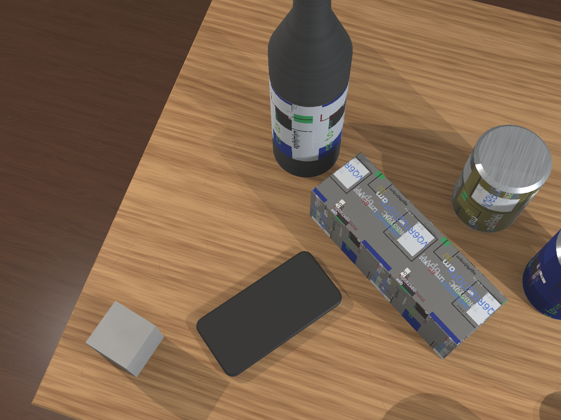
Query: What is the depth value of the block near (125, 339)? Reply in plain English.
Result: The distance between the lens and the block near (125, 339) is 666 mm.
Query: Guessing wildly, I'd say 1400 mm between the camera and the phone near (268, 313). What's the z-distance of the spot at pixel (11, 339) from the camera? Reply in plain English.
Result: Measured from the camera, the spot at pixel (11, 339) is 1343 mm away.
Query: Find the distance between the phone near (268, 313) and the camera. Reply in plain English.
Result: Measured from the camera, the phone near (268, 313) is 714 mm away.
